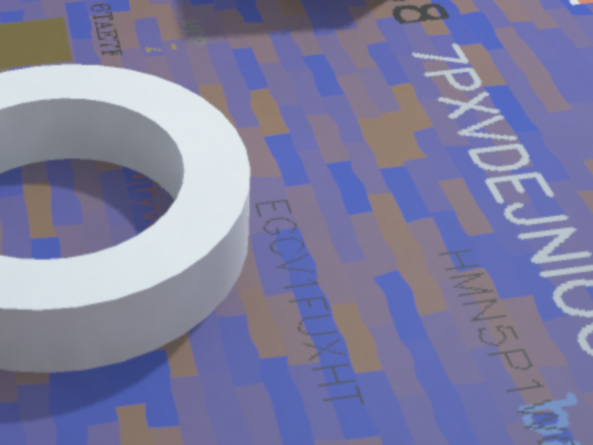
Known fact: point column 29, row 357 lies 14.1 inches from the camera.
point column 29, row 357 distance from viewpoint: 14.1 inches
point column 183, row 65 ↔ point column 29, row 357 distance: 6.8 inches
